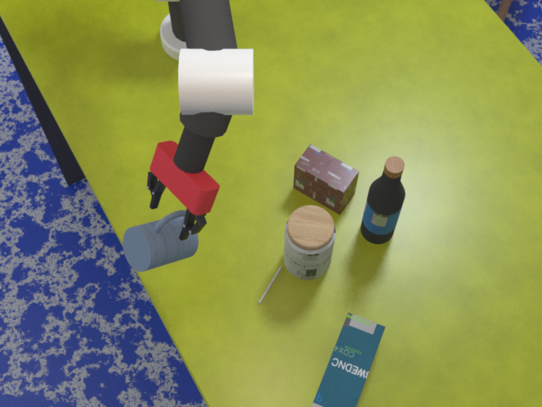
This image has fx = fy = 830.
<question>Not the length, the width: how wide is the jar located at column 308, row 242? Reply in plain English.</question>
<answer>Just about 0.08 m.</answer>
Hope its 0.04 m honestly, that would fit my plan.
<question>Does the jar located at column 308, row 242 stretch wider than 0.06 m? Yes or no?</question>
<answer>yes</answer>
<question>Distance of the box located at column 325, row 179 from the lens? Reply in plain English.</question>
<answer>The camera is 1.43 m from the box located at column 325, row 179.</answer>
